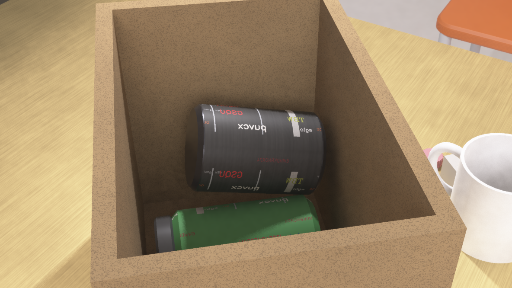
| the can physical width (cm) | 7 |
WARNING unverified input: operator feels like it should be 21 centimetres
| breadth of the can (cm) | 7 |
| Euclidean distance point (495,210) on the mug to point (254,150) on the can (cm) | 23 |
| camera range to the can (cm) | 55 |
